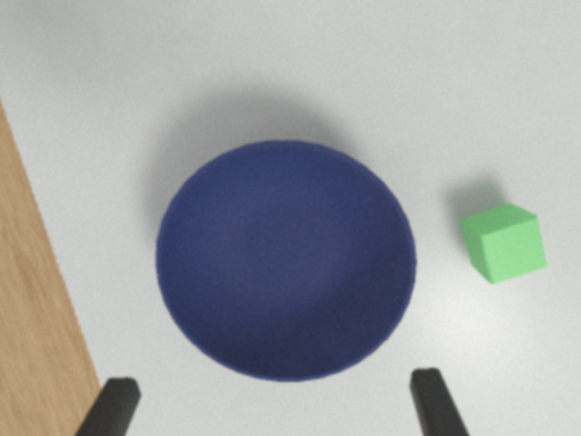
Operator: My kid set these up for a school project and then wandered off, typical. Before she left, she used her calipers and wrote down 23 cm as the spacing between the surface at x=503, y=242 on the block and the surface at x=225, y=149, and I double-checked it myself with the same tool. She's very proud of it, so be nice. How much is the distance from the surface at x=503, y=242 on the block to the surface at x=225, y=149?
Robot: 23 cm.
